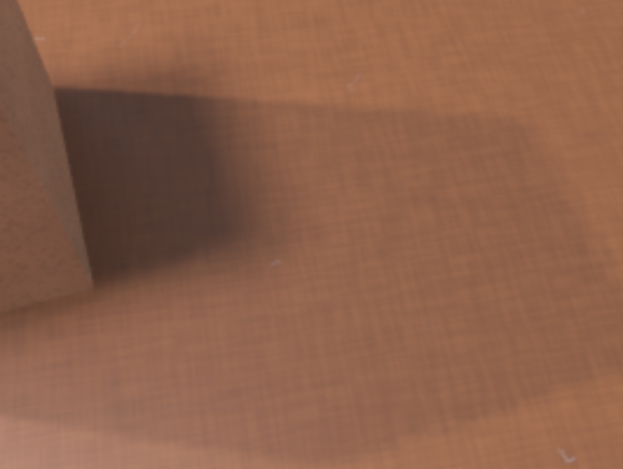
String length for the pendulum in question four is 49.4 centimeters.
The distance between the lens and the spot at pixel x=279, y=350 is 22.6 centimeters.
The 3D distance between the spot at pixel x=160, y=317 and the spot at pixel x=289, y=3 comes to 12.8 centimeters.
